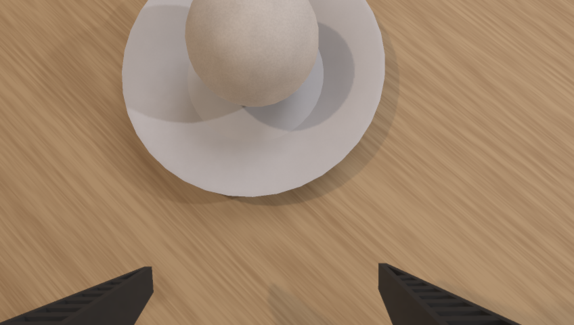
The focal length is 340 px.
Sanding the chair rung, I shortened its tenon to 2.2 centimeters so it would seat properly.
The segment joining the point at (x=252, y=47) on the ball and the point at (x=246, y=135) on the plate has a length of 7 centimeters.
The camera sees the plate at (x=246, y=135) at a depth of 20 centimeters.
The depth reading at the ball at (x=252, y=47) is 14 centimeters.
